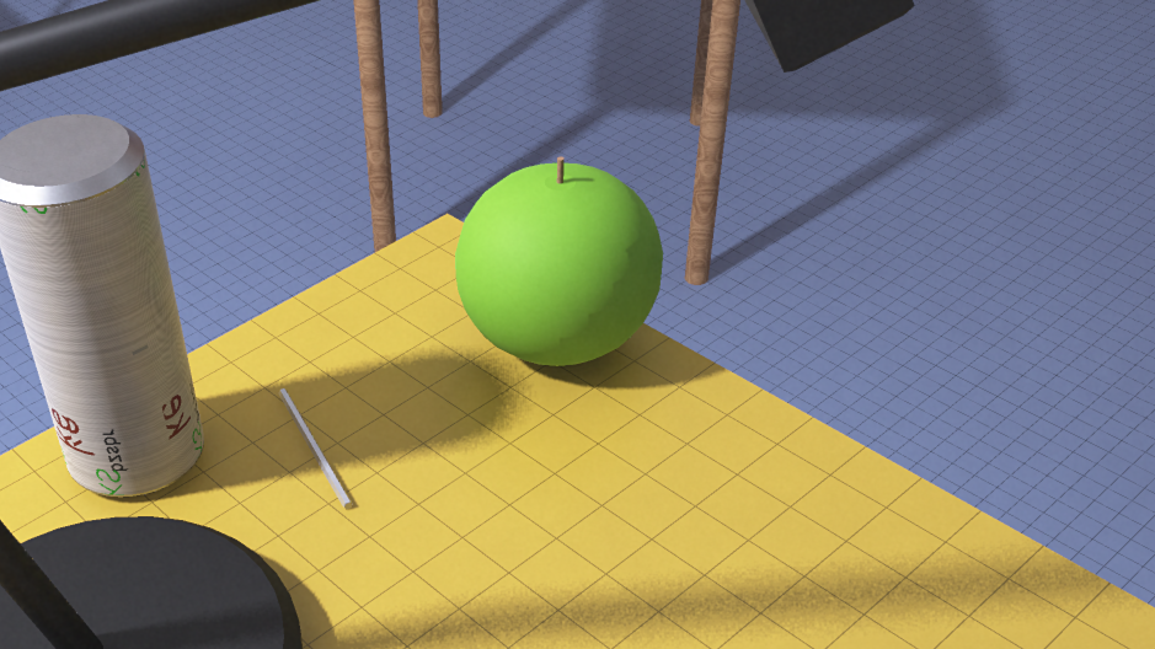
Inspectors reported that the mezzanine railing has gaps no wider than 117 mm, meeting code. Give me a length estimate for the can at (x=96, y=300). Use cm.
13.7 cm
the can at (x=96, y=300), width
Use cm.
5.1 cm
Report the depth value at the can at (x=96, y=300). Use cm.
44.3 cm
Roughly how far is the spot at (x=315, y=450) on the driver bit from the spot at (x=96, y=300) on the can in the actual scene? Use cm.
11.1 cm
